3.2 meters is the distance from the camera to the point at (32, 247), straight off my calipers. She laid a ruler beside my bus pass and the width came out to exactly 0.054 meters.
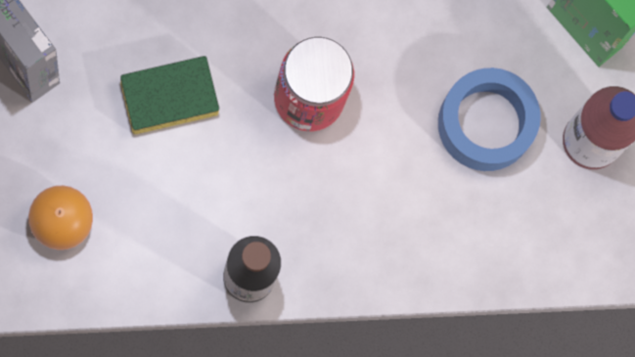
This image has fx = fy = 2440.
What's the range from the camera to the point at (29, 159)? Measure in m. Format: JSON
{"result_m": 3.2}

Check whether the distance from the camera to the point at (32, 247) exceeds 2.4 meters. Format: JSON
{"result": true}

